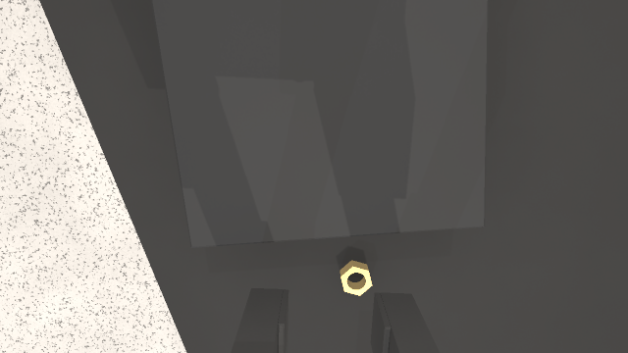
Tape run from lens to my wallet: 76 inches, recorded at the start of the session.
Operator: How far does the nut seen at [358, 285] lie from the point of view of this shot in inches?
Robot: 7 inches
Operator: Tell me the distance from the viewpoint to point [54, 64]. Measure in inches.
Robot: 6.4 inches
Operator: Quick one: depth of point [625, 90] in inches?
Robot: 6.3 inches
